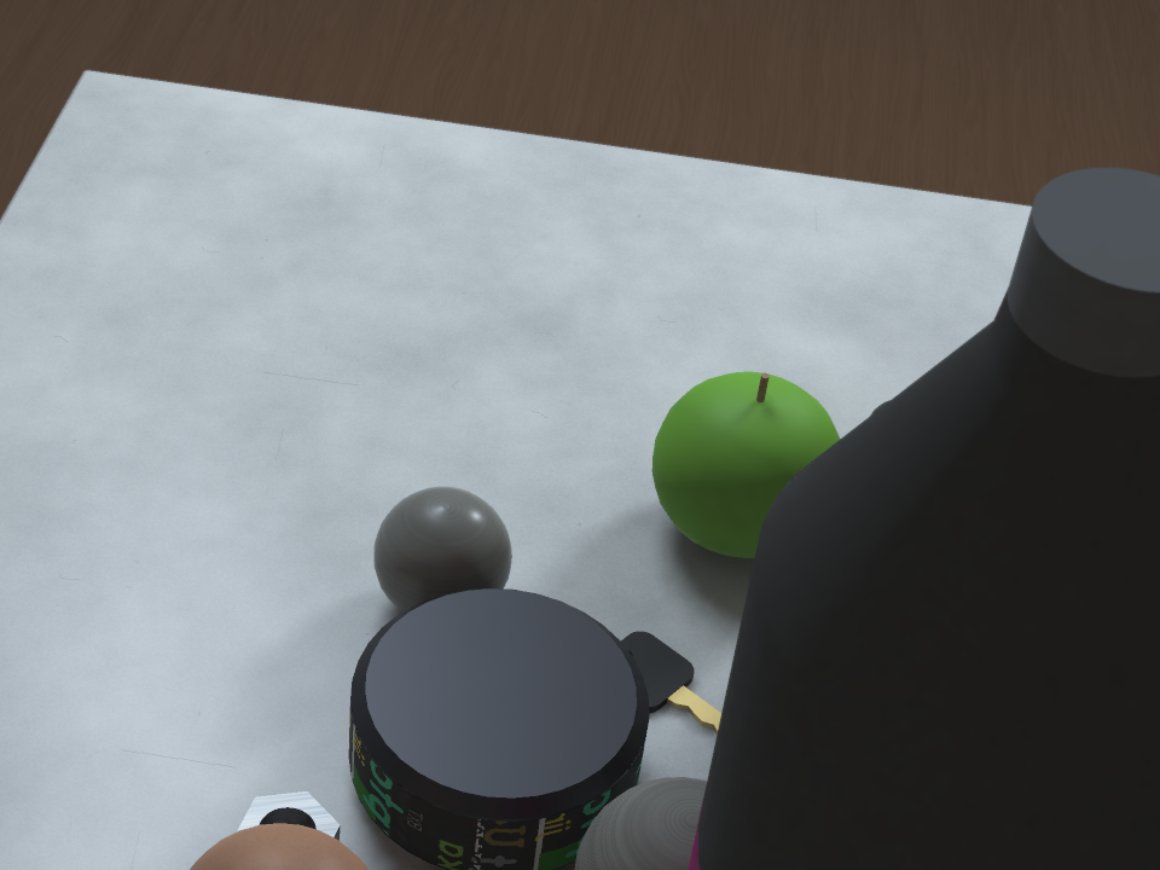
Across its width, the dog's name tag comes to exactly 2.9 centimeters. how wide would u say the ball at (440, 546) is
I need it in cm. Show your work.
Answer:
Depth ≈ 64.6 cm
Edge pixels: (374, 559), (505, 528)
Size in pixels = √((505 − 374)² + (559 − 528)²) = 135 px
Focal length ≈ 2130 px
True size = depth × size in pixels / focal length = 64.6 × 135 / 2130 = 4.1 cm
